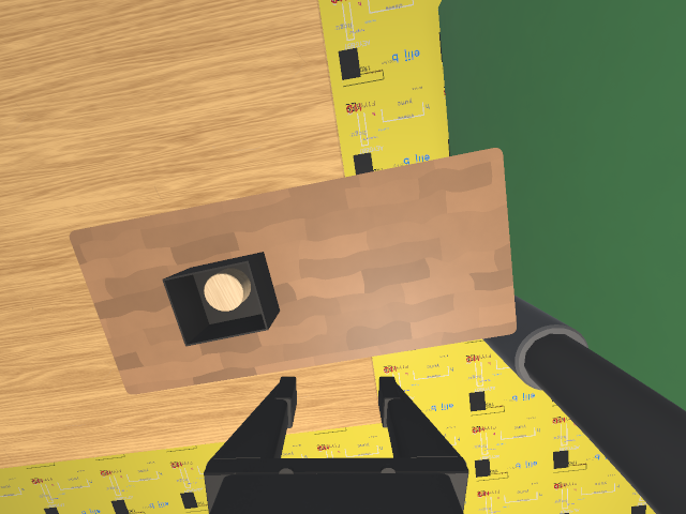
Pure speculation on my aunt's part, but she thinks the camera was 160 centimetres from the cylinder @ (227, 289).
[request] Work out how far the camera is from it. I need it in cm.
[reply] Roughly 33.3 centimetres.
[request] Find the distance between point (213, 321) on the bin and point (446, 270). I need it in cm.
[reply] That's roughly 30.3 centimetres.
